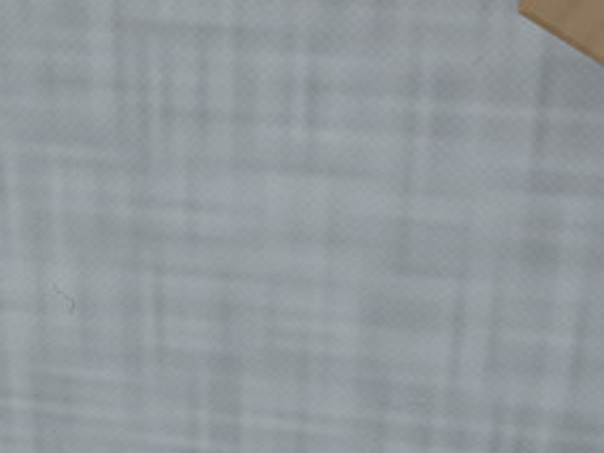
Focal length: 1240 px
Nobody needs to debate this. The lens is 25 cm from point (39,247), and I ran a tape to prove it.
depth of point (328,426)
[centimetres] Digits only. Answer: 25
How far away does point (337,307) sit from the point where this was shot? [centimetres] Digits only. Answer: 24
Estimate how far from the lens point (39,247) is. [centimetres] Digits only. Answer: 25
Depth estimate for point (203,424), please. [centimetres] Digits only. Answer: 26
